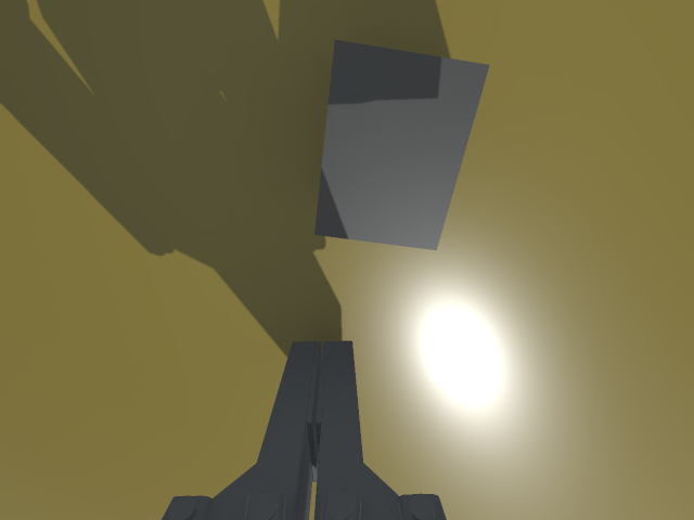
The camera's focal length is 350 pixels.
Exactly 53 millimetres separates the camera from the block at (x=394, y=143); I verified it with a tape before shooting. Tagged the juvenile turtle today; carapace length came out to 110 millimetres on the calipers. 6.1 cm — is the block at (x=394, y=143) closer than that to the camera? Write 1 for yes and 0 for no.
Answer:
1
